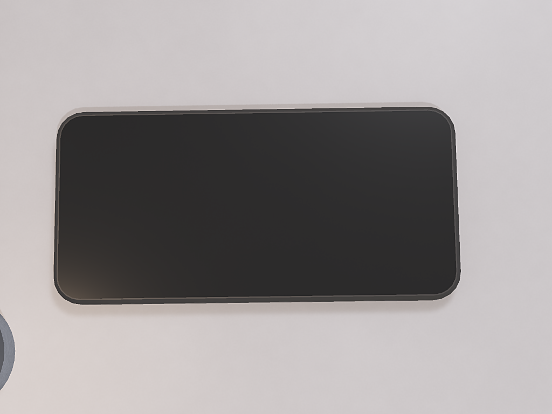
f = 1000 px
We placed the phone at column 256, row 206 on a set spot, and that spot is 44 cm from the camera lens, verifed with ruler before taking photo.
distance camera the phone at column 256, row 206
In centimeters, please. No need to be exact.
44 cm.
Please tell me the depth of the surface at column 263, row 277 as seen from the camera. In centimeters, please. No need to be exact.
About 44 cm.
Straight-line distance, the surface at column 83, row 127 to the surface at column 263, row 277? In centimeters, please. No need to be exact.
About 11 cm.
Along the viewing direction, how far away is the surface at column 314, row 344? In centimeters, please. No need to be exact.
About 44 cm.
